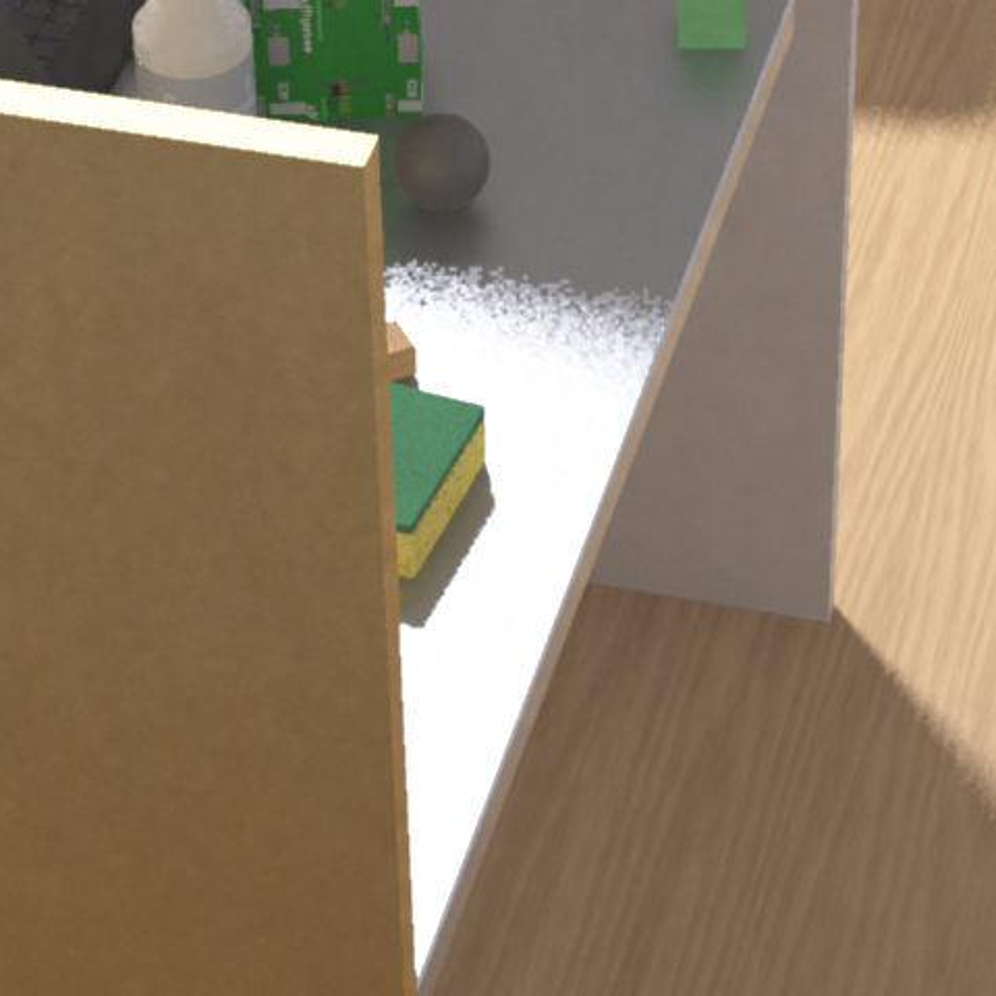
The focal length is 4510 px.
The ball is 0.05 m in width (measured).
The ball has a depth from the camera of 2.31 m.
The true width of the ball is 0.05 m.
